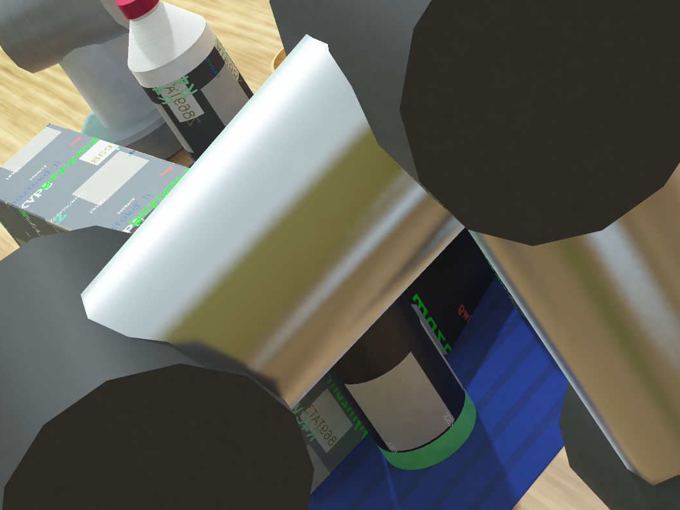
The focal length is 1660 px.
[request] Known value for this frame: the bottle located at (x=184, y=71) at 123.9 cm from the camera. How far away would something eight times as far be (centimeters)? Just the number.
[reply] 991.2
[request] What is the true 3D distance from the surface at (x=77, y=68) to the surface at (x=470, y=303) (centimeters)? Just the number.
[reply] 47.2
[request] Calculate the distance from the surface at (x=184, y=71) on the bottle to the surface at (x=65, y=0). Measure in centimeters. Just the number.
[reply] 12.4
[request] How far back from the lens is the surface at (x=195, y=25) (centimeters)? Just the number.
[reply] 124.4
